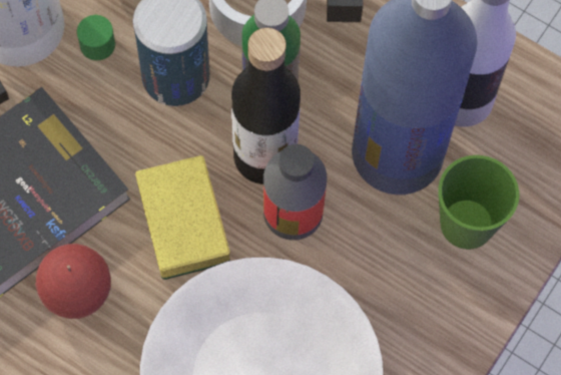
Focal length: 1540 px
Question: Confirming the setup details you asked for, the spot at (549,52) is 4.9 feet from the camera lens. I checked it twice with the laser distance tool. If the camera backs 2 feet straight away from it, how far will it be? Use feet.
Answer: 6.9

